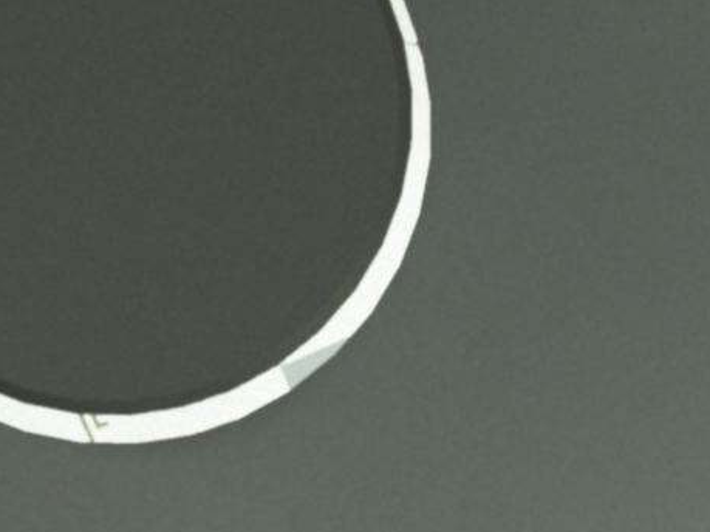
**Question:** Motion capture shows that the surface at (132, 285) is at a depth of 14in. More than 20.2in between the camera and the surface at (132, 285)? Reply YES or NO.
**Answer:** NO

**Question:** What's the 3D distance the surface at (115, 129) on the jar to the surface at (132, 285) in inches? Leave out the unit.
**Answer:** 0.8

